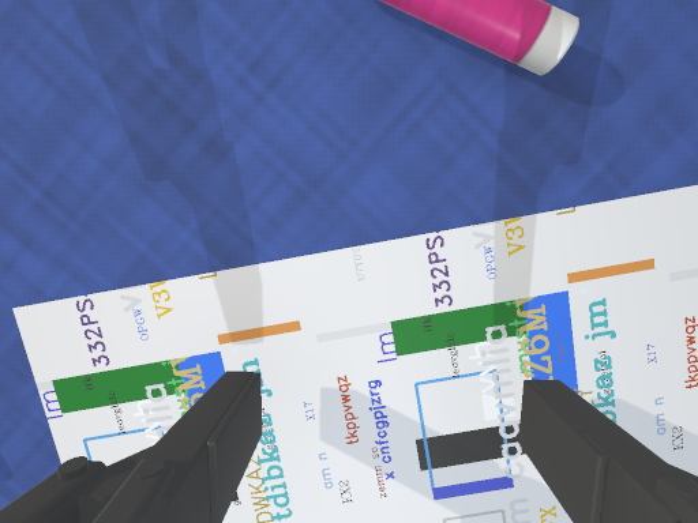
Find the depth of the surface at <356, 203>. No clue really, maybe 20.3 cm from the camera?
12.3 cm
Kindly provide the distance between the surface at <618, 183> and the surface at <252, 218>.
13.2 cm
